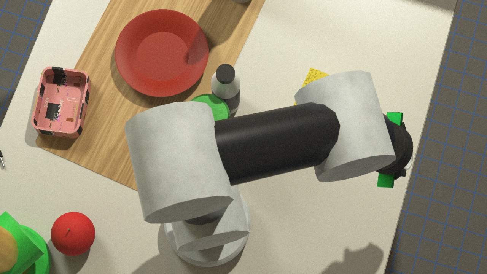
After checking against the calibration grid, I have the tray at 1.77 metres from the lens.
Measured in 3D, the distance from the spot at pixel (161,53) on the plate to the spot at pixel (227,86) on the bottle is 0.23 metres.
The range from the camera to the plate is 1.8 metres.
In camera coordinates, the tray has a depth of 1.77 metres.
